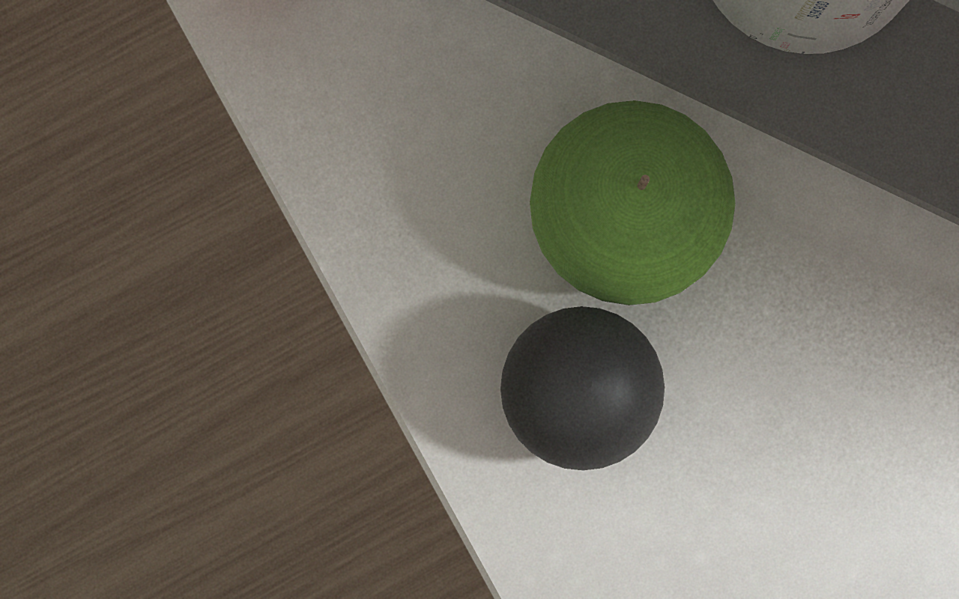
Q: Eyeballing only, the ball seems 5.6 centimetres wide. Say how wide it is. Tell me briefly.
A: It's about 4.9 centimetres across.
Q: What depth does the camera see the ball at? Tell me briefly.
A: Looks like 45.3 centimetres.
